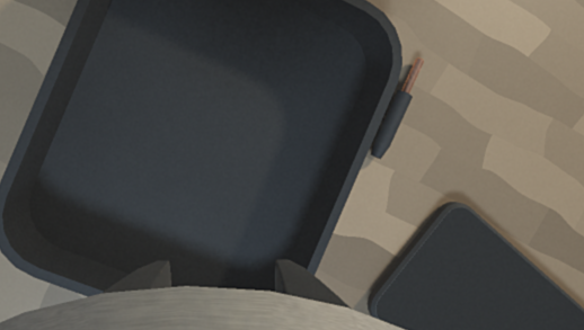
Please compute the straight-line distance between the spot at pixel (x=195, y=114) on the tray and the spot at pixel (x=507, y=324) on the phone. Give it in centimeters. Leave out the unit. 18.3
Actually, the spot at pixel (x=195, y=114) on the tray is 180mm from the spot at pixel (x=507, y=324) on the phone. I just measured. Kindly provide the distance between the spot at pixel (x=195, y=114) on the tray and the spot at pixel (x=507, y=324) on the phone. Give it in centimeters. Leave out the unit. 18
